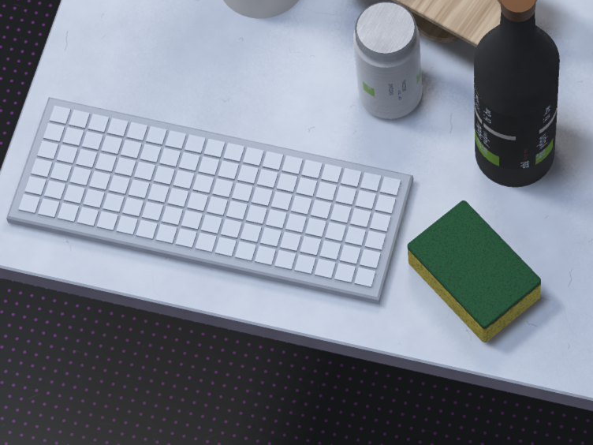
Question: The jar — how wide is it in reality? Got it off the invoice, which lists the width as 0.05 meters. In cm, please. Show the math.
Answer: Real size = 5.0 cm (given)
There's nothing to calculate: the width is 5.0 cm.
